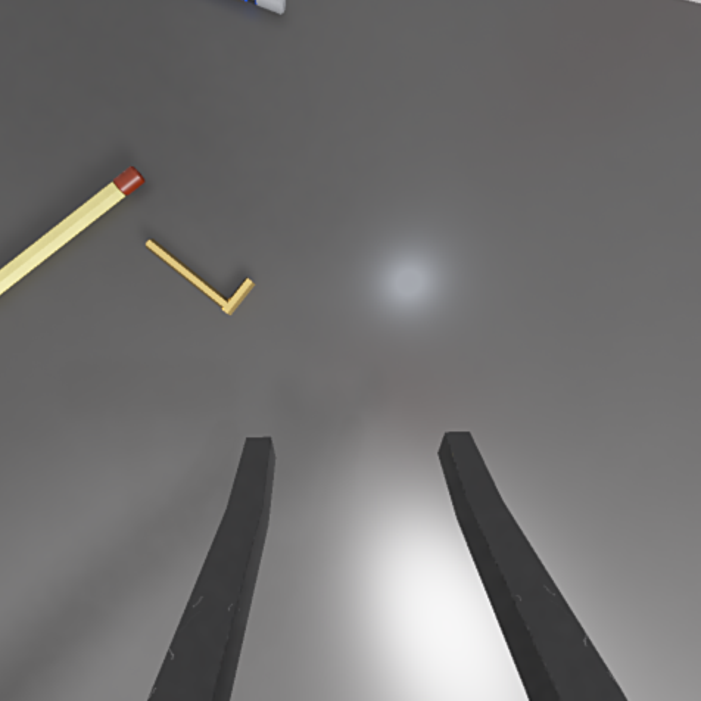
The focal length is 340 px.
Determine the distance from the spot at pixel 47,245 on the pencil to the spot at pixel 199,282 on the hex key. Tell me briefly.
About 7.9 cm apart.

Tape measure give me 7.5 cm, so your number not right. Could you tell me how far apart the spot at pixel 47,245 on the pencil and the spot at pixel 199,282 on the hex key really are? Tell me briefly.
Straight line: 7.5 cm.

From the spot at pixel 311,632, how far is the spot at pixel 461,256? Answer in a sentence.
I get 24.2 cm.

